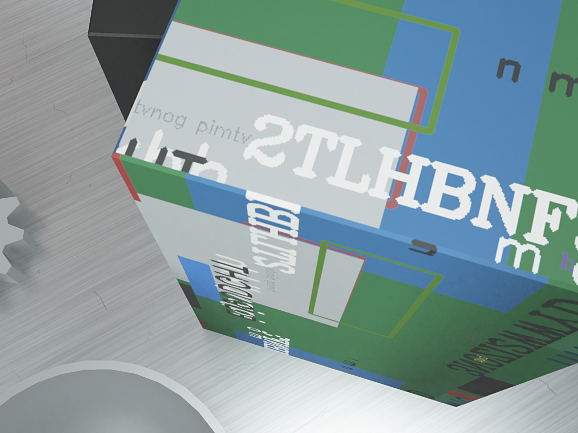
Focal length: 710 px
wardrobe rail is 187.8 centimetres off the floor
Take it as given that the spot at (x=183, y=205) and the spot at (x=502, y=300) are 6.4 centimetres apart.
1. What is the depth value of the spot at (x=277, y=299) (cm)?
19.1 centimetres.
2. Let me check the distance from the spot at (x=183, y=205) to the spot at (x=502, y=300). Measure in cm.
6.4 centimetres.
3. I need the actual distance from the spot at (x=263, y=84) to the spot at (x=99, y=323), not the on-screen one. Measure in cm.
17.6 centimetres.
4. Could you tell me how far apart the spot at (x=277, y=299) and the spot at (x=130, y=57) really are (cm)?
11 centimetres.
